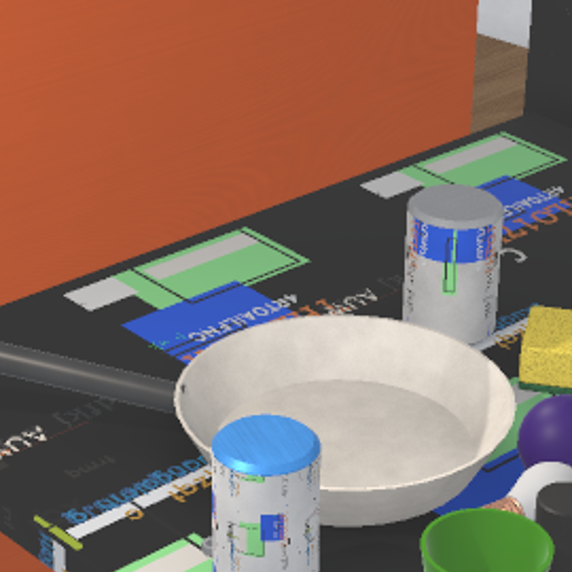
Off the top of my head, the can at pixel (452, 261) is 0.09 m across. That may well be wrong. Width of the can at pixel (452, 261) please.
0.07 m
